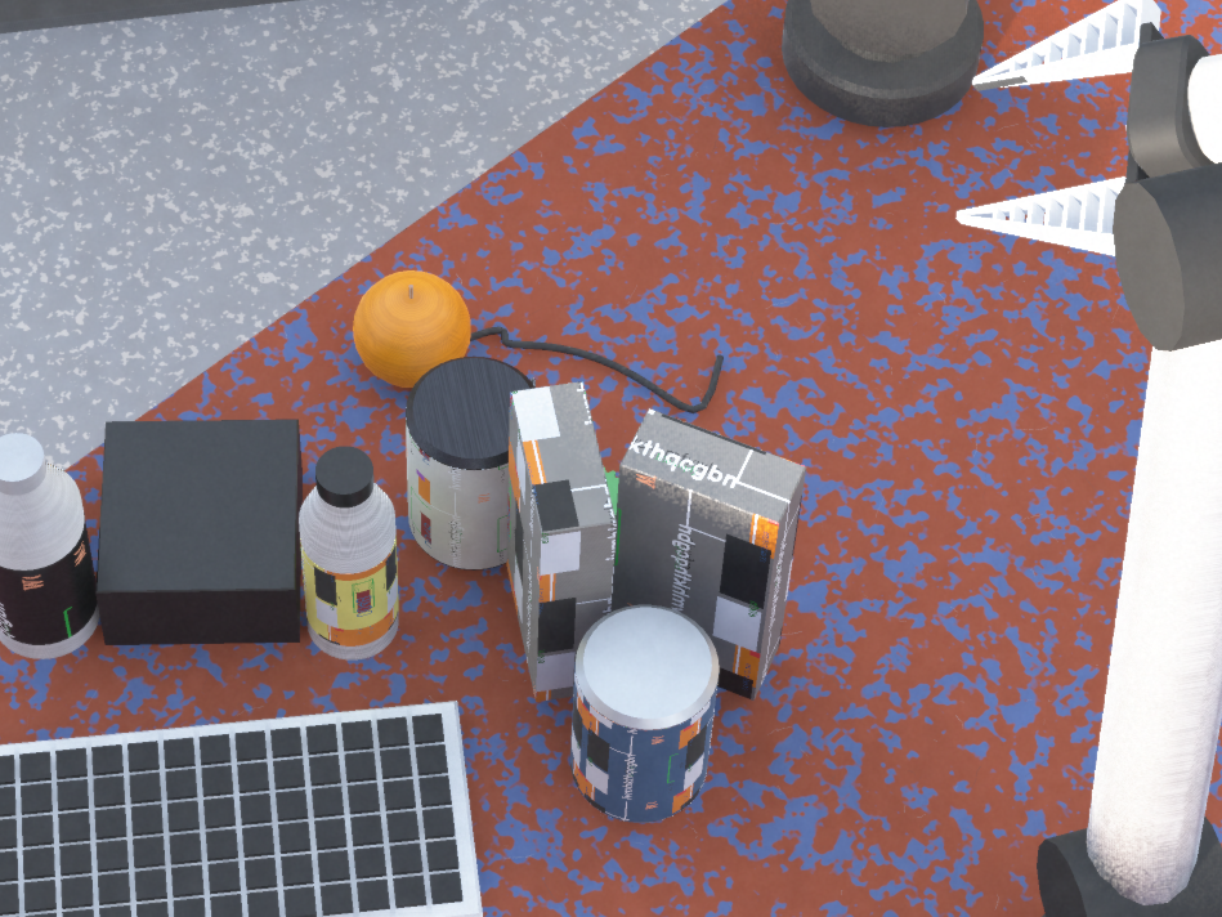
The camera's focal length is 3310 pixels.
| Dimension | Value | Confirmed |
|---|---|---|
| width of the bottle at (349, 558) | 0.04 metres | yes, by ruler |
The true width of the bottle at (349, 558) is 0.04 metres.
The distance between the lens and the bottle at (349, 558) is 1.4 metres.
